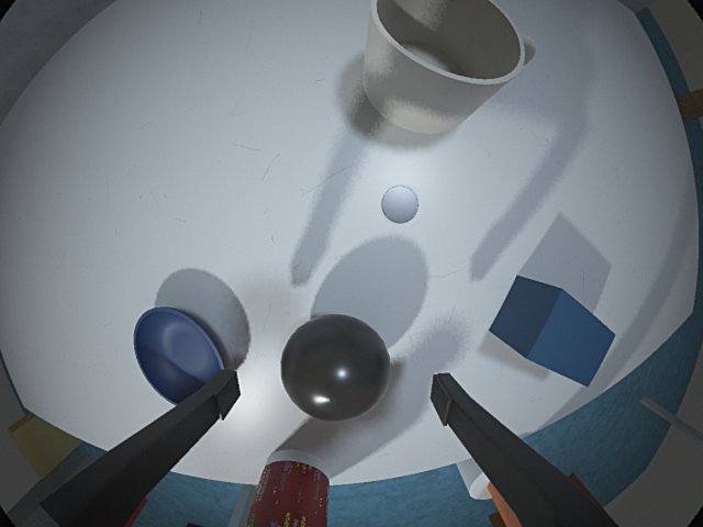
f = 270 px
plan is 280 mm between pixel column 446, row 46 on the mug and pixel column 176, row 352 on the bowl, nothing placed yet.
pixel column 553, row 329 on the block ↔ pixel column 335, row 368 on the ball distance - 141 mm
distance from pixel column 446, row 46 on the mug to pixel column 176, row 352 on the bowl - 341 mm
